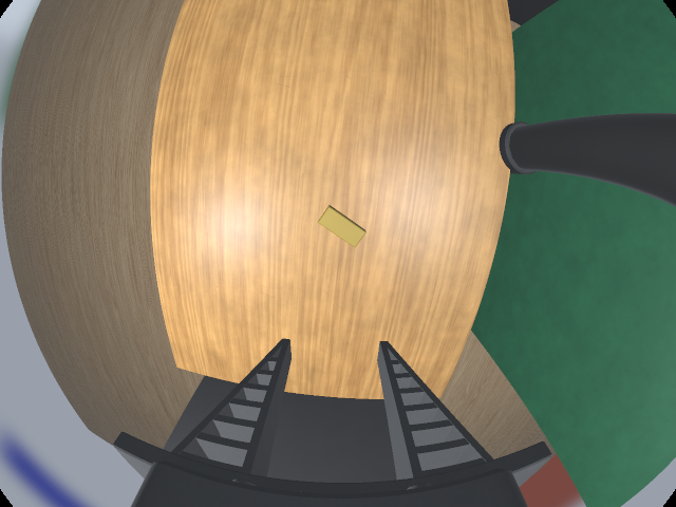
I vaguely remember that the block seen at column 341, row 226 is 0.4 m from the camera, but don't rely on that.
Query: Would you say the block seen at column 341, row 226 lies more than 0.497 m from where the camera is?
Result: No.
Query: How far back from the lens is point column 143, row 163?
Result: Around 1.164 m.
